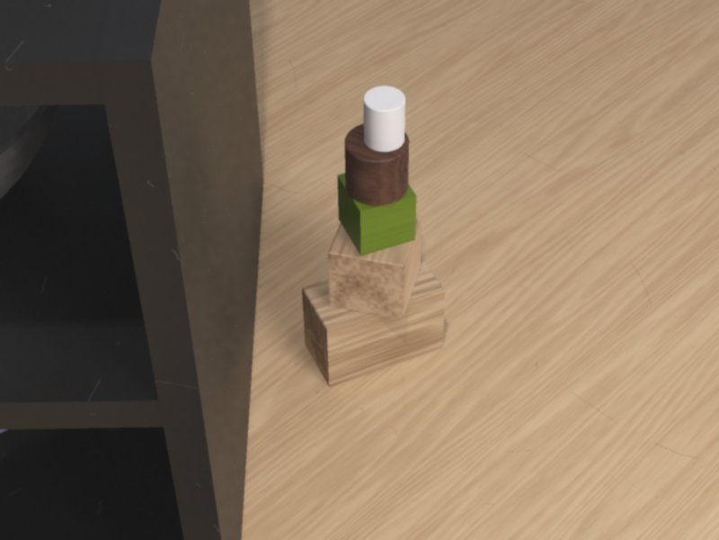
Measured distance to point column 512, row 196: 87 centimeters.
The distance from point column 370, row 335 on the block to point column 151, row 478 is 14.5 centimeters.
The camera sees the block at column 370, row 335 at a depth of 73.8 centimeters.
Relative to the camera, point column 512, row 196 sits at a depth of 87 centimeters.
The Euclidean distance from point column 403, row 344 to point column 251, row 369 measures 9 centimeters.
